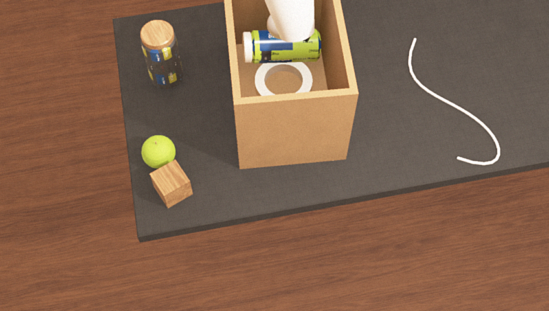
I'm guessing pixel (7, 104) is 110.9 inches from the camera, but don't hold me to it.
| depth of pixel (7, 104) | 95.8 inches |
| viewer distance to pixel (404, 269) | 84.5 inches |
